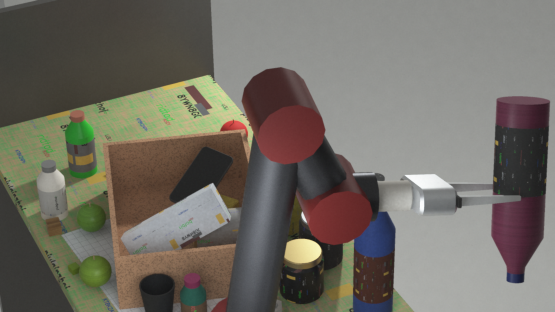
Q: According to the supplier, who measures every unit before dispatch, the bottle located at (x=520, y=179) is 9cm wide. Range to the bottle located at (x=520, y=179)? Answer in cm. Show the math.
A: Physical size ≈ 9.0 cm (given)
Edges: (492, 188), (545, 190)
Size in pixels = √((545 - 492)² + (190 - 188)²) = 53 px
Focal length ≈ 1430 px
Depth = focal length × physical size / size in pixels = 1430 × 9.0 / 53 = 242.8 cm
